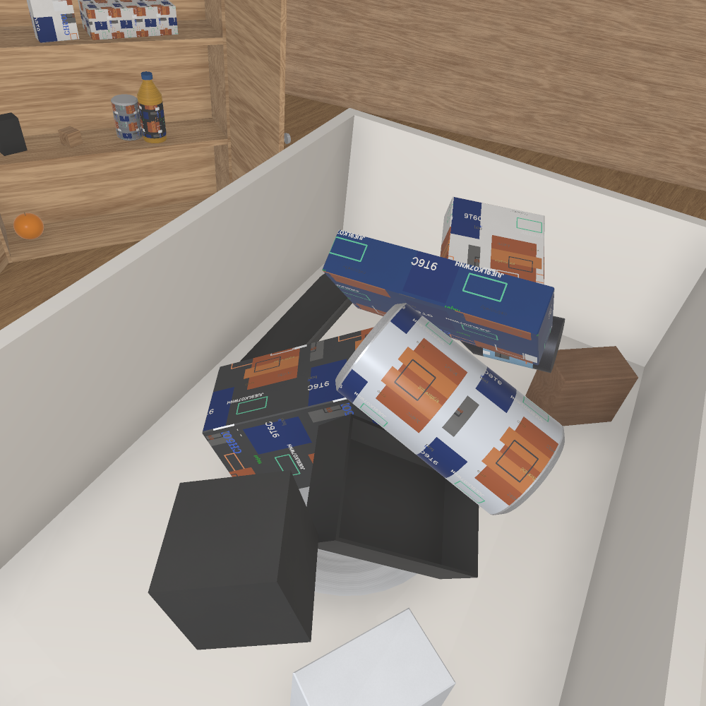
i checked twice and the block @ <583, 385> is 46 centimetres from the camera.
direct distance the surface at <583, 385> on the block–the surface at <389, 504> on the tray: 20 centimetres.
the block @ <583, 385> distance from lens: 46 centimetres.
